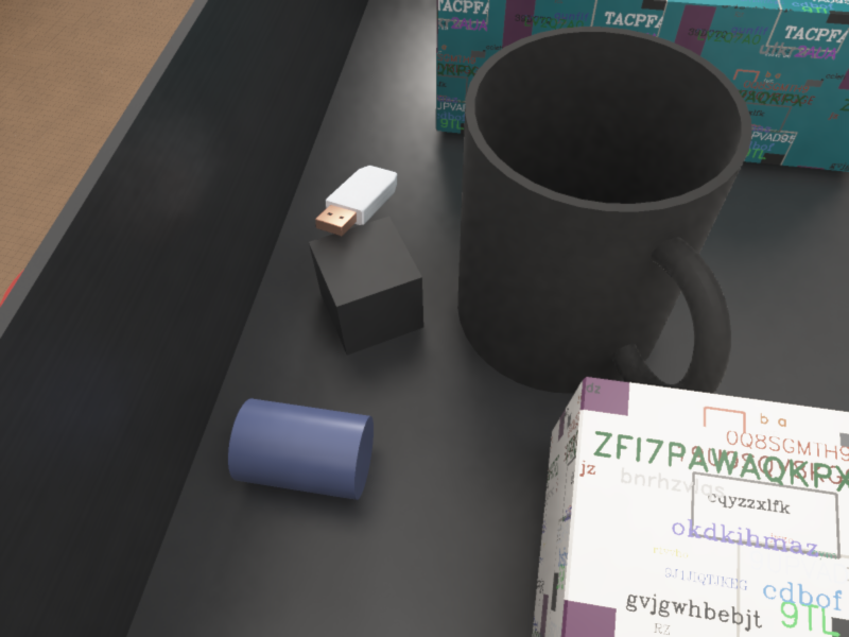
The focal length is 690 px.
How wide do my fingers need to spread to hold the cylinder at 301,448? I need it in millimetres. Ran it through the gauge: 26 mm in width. 26 millimeters
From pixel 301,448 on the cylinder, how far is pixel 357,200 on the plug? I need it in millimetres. 97 millimeters
